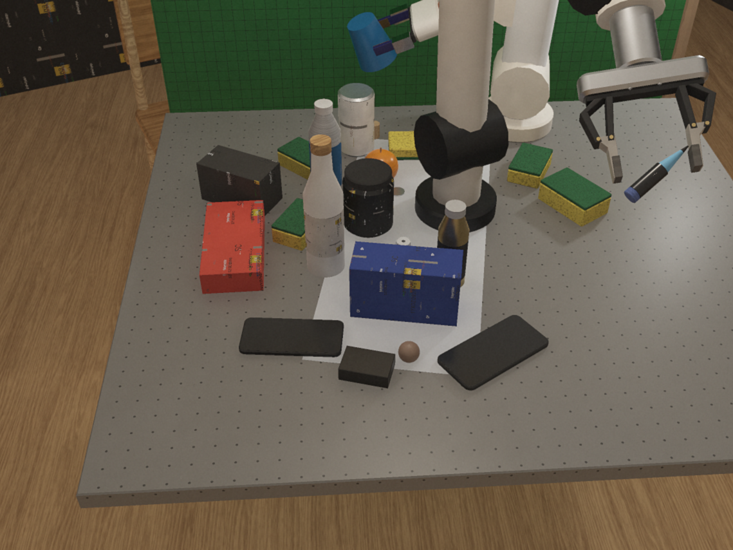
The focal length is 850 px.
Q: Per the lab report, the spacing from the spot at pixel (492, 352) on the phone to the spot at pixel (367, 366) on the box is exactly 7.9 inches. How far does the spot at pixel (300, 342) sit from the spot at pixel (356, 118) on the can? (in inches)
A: 21.8
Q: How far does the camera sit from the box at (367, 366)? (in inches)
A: 50.5
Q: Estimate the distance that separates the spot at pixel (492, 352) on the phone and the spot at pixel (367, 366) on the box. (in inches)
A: 7.9
